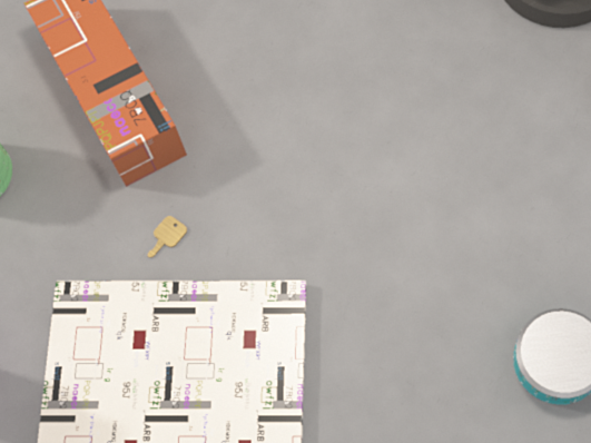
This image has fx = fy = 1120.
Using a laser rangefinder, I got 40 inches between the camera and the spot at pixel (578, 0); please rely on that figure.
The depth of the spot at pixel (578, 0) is 40 inches.
